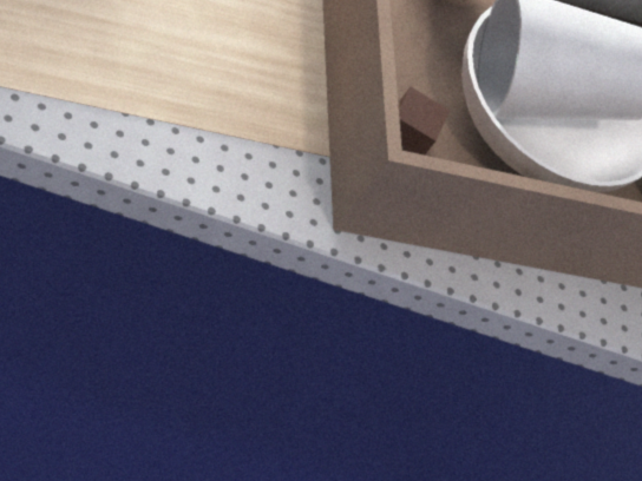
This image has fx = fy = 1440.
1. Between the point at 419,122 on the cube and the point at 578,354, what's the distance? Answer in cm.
~17.2 centimeters
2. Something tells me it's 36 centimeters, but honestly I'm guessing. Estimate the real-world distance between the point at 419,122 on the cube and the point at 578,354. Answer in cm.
~17.2 centimeters
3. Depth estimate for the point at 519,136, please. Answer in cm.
~91.6 centimeters
